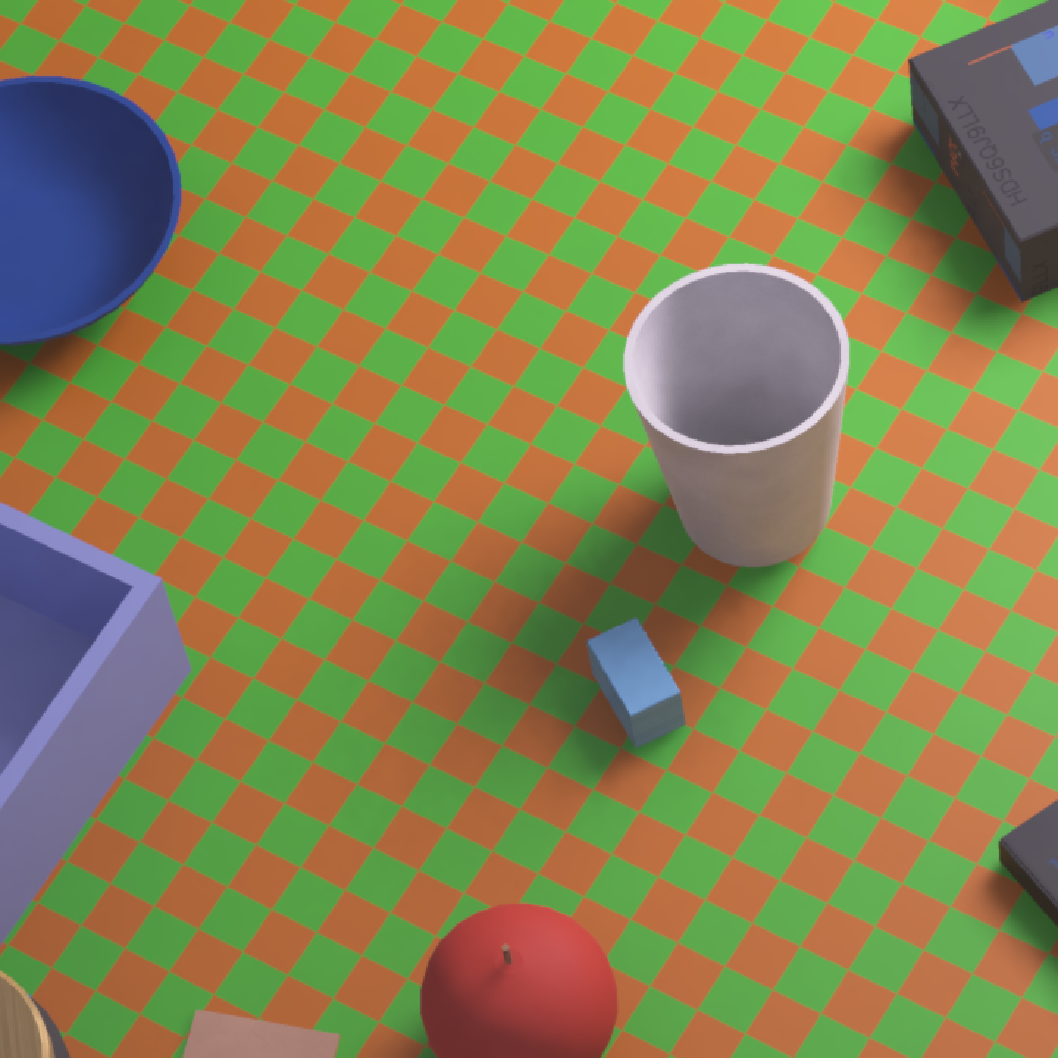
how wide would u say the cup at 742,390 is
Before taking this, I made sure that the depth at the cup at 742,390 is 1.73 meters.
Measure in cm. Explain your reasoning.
Distance ≈ 173.0 cm (as stated)
Endpoints: (633, 400), (840, 427)
Apparent size = √((840 − 633)² + (427 − 400)²) = 209 px
Focal length ≈ 4990 px
Actual size = distance × apparent size ÷ focal length = 173.0 × 209 ÷ 4990 = 7.2 cm
